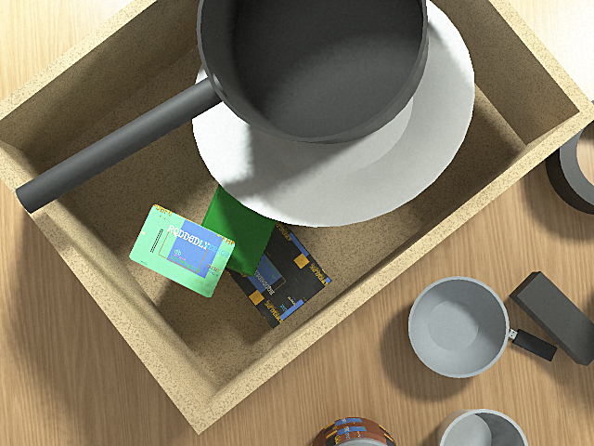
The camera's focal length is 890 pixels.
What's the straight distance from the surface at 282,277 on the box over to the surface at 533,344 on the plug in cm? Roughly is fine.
25 centimetres.

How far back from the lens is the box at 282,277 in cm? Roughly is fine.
82 centimetres.

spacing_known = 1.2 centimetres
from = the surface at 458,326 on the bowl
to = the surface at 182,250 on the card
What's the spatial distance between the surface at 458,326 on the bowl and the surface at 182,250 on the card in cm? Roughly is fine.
Roughly 27 centimetres. The 1.2 centimetres figure must have the wrong number or unit.

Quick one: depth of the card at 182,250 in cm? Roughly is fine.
79 centimetres.

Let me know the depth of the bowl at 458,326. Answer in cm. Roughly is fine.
85 centimetres.

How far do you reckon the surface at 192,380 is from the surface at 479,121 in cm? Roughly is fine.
37 centimetres.

